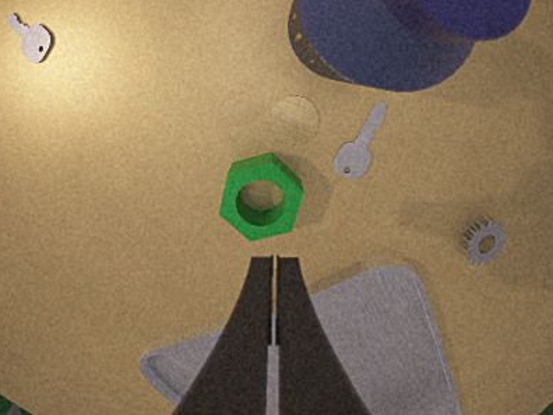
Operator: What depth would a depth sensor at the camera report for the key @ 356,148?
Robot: 176 mm
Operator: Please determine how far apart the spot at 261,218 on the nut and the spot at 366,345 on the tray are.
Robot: 132 mm
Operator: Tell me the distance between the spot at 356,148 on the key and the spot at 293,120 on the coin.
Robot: 37 mm
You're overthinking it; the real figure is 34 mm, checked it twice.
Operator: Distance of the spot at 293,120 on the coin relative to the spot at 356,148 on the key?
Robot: 34 mm
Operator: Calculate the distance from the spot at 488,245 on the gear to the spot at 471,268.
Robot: 21 mm
